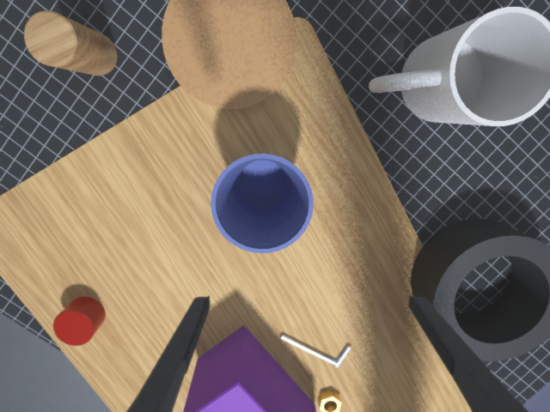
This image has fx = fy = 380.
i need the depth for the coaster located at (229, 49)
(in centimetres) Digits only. 29.3
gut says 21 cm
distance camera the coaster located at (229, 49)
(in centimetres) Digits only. 29.3
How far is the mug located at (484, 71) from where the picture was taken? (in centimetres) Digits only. 30.1
